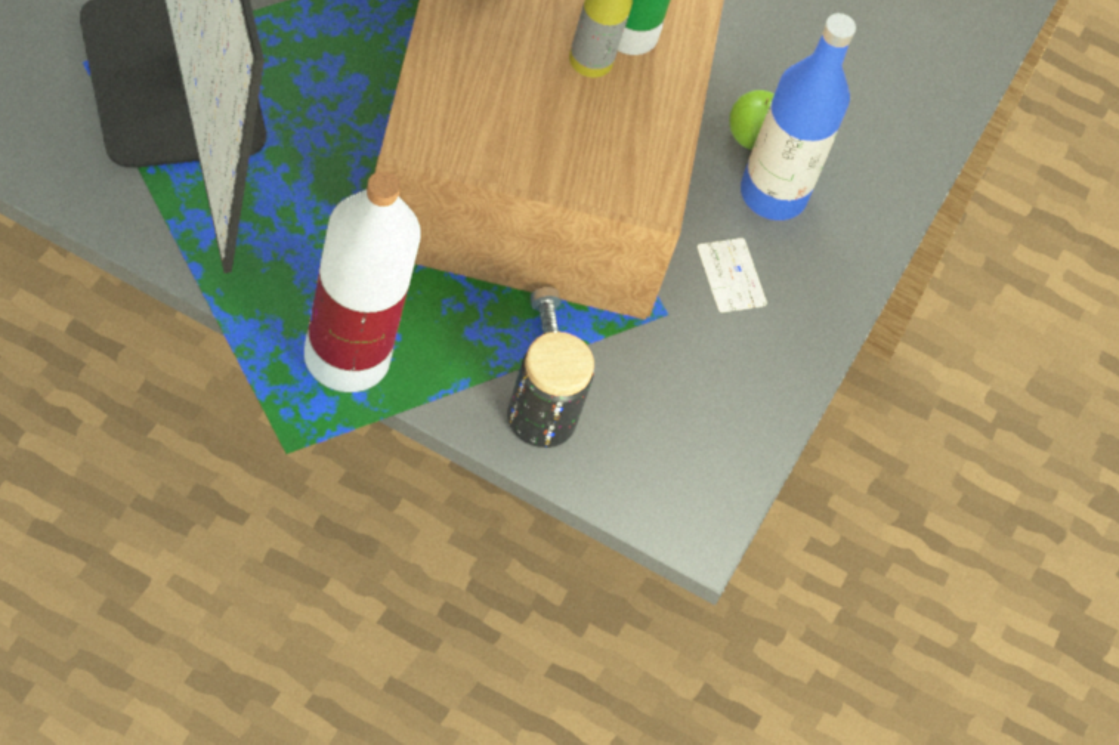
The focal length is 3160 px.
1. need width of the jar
0.07 m
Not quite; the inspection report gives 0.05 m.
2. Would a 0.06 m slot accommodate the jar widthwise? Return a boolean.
true
